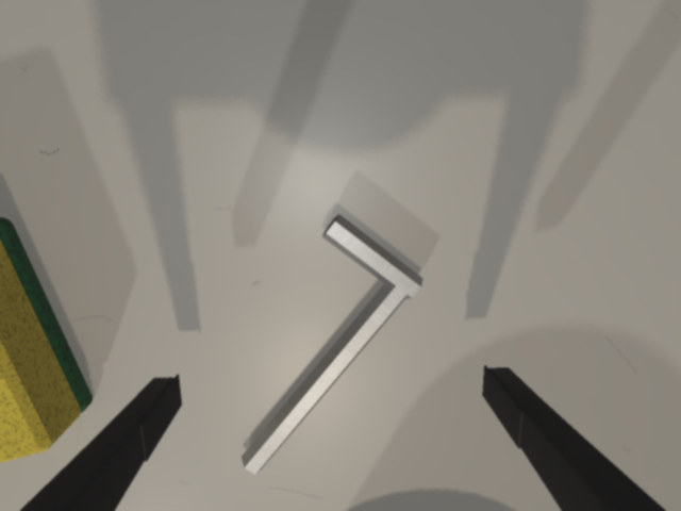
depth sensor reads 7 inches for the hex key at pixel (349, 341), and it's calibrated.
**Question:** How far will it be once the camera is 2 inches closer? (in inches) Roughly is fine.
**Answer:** 5

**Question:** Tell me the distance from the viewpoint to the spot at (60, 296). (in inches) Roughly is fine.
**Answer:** 7

